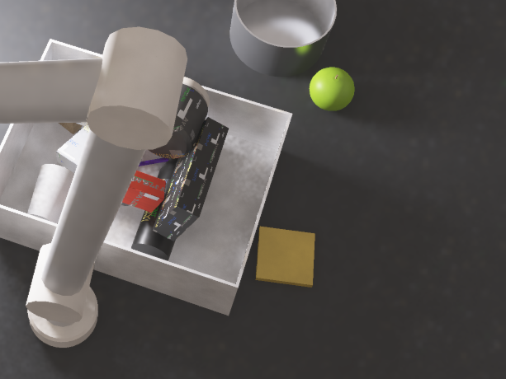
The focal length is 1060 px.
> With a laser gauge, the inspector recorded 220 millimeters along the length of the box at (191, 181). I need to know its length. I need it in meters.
0.22 meters
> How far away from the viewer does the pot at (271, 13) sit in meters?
approximately 2.15 meters
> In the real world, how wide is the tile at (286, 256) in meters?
approximately 0.1 meters
